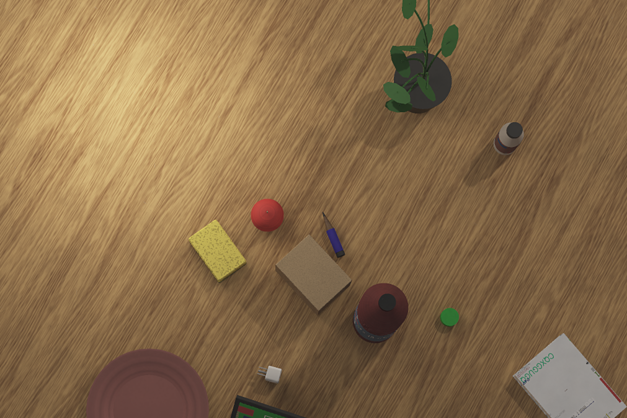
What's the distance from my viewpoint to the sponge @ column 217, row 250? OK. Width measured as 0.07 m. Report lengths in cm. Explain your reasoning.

Actual span = 7.0 cm (given)
Endpoints: (203, 261), (231, 240)
Span in the image = sqrt((231 - 203)**2 + (261 - 240)**2) = 35 px
Focal length ~ 1430 px
Distance = focal length * actual span / span in the image = 1430 * 7.0 / 35 = 286.0 cm
